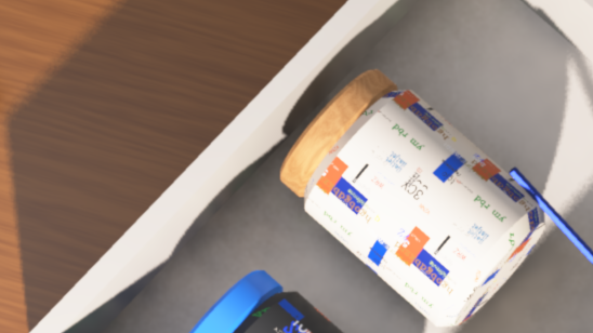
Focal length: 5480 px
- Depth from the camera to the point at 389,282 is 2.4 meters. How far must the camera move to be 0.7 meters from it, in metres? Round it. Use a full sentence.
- That comes to 1.7 meters.
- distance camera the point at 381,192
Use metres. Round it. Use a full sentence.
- Measured from the camera, the point at 381,192 is 2.4 meters away.
